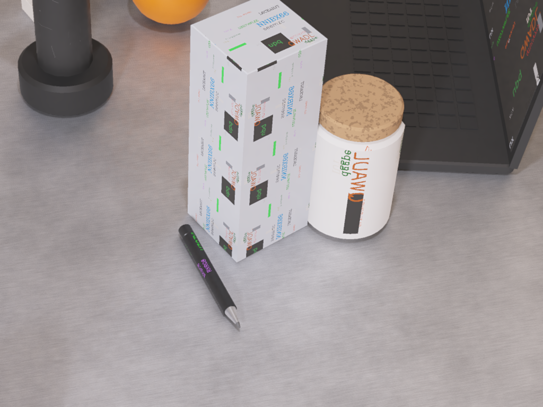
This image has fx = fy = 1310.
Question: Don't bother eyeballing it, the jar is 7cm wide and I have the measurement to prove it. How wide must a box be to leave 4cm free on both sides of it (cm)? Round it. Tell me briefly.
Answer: Going by the figure you gave, it's 15cm.

